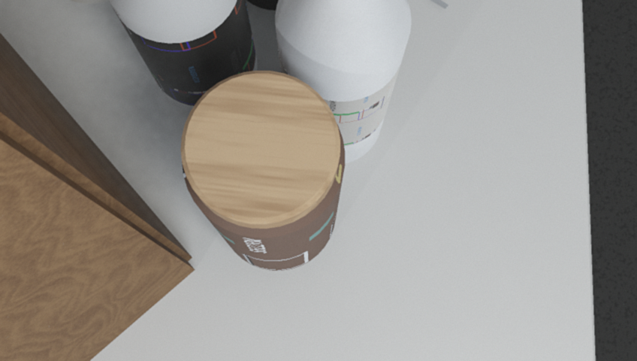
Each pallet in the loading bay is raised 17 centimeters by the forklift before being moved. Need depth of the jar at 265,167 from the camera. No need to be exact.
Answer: 28 centimeters
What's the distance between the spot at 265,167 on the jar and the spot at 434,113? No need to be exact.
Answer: 19 centimeters
